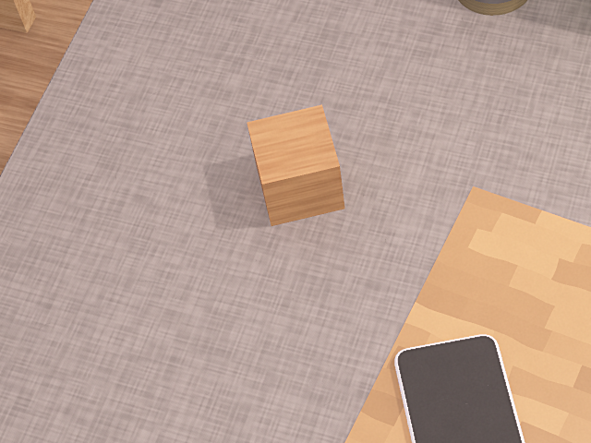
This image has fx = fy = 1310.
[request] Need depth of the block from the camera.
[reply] 97 centimeters
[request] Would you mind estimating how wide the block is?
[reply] 6 centimeters
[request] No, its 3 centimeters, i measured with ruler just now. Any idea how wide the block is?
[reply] 3 centimeters
